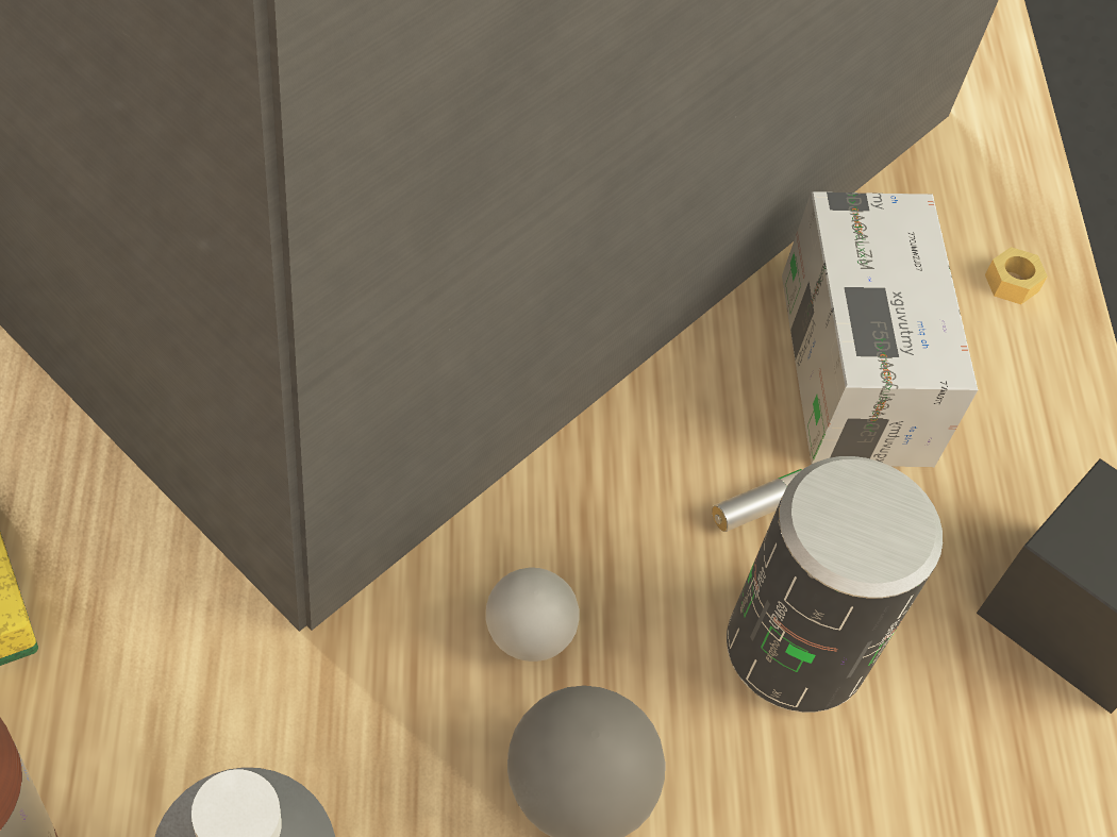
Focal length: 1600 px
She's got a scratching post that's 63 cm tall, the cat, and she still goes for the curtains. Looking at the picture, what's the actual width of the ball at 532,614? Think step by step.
Depth ~ 71.9 cm
Endpoints: (486, 614), (579, 614)
Size in pixels = 579 - 486 = 93 px
Actual size = depth * size in pixels / focal length = 71.9 * 93 / 1600 = 4.2 cm
